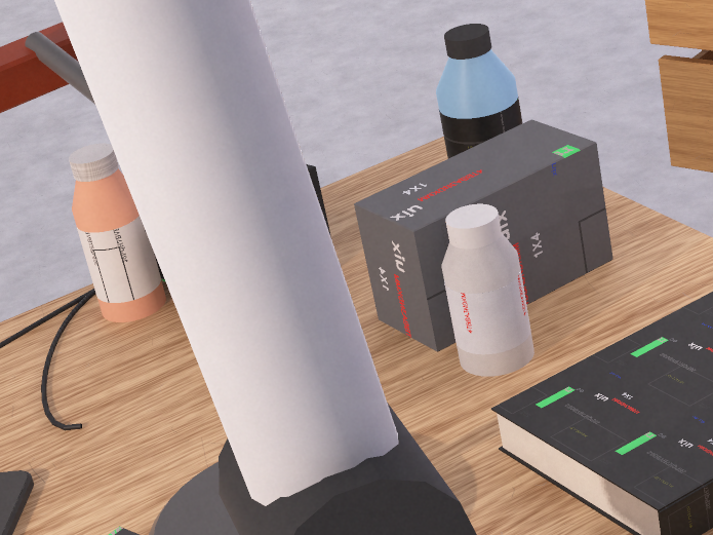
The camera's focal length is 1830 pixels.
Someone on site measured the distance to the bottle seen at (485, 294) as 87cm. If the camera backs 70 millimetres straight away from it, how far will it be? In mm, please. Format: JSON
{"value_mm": 940}

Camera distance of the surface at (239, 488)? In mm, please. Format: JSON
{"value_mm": 621}

